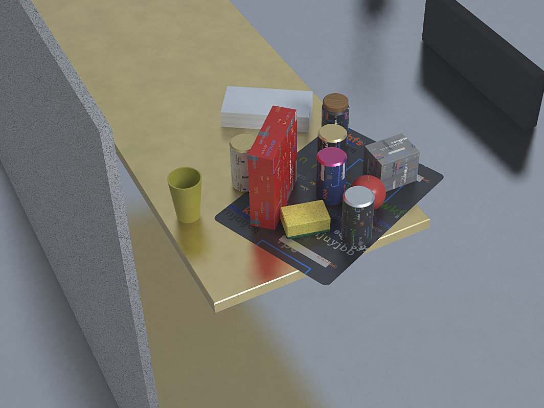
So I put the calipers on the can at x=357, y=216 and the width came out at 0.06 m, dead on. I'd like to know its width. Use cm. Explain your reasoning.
Actual size ≈ 6.0 cm (from the question)
There's nothing to calculate: the width is 6.0 cm.
